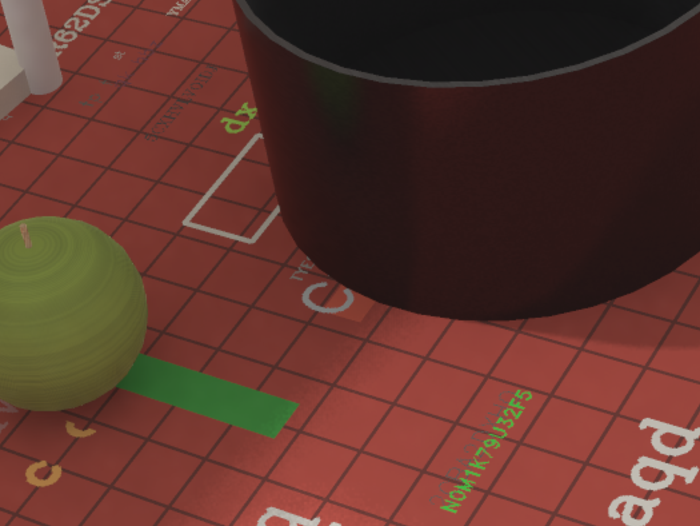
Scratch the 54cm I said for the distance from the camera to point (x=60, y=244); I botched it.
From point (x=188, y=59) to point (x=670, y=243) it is 25.9cm.
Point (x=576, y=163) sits 81.5cm from the camera.
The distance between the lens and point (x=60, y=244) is 82.6cm.
